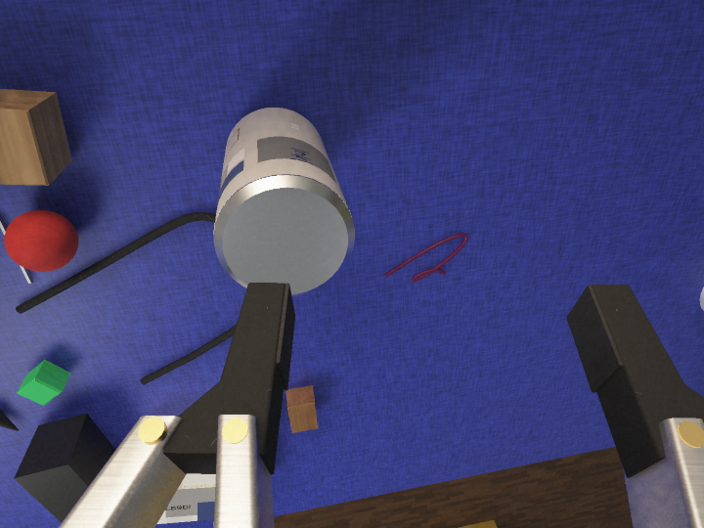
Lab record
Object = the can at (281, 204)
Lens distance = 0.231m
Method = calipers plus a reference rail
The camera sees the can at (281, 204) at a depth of 0.231m.
